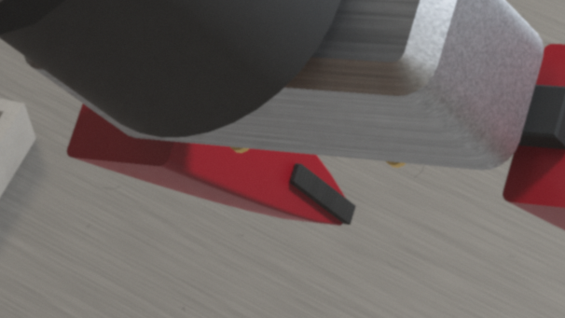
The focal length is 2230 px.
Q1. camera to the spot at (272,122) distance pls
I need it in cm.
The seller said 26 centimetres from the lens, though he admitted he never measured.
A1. About 38.3 centimetres.

